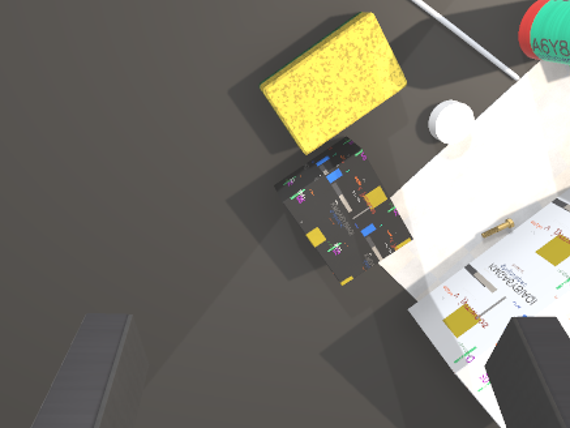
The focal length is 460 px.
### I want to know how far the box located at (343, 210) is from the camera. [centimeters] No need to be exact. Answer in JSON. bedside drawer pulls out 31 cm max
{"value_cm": 39}

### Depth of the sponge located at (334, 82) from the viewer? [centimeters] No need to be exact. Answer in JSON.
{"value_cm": 36}

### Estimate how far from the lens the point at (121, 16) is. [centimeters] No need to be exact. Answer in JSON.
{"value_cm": 33}

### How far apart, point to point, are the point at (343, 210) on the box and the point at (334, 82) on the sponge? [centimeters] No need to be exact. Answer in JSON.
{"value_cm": 11}

